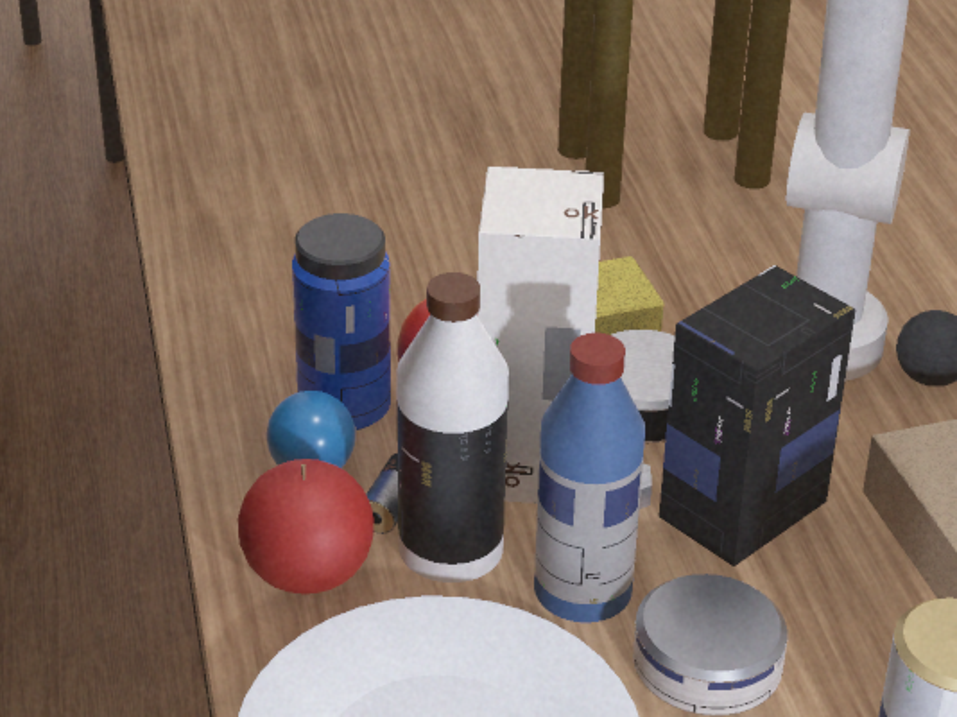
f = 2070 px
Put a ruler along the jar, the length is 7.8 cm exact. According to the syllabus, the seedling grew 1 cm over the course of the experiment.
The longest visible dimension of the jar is 7.8 cm.
